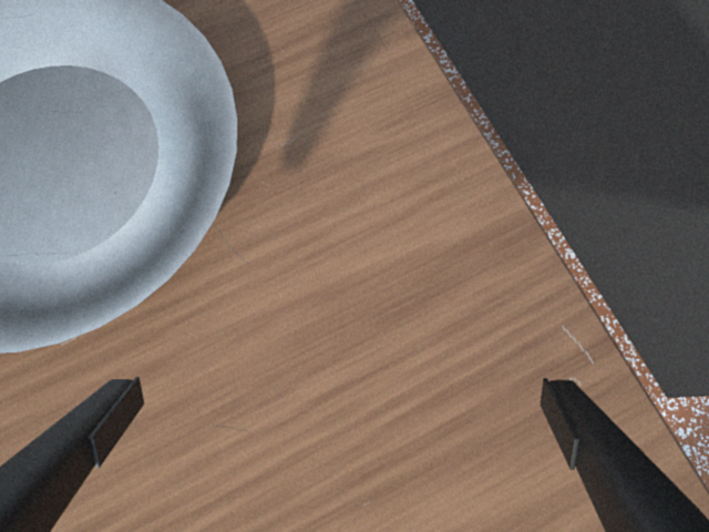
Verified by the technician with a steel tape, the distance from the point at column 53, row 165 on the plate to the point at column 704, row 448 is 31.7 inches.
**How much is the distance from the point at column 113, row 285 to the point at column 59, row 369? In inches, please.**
Around 1.2 inches

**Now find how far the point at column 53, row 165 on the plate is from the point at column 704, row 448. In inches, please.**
31.7 inches

